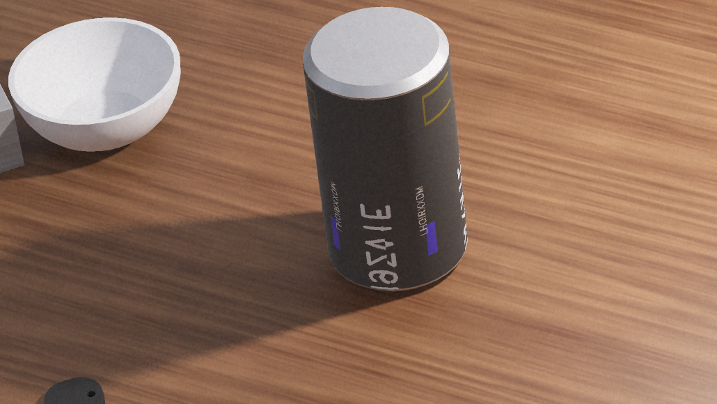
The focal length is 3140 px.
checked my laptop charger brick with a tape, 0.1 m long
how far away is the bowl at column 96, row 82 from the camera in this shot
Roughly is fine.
Looks like 1.6 m.
